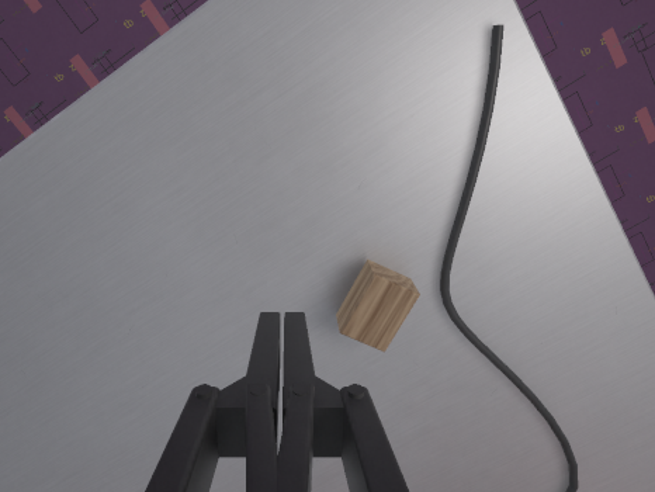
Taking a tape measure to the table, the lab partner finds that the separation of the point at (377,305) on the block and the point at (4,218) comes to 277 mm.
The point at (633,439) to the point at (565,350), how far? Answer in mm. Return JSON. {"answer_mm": 114}
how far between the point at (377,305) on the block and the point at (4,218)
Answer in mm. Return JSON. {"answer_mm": 277}
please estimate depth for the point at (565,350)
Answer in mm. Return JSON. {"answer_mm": 396}
